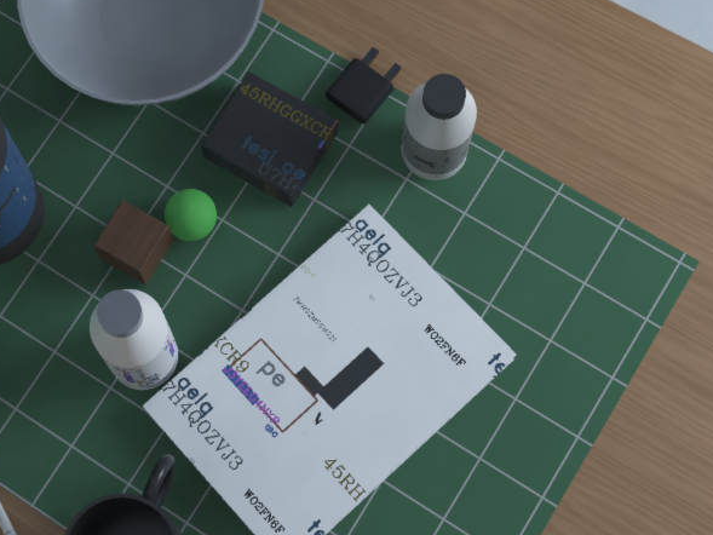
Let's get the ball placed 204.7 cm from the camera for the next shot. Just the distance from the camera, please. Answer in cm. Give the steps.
Actual size ~ 3.8 cm
Endpoints: (165, 214), (216, 214)
Apparent size = 216 - 165 = 51 px
Focal length ~ 1640 px
Depth = focal length * actual size / apparent size = 1640 * 3.8 / 51 = 122.2 cm
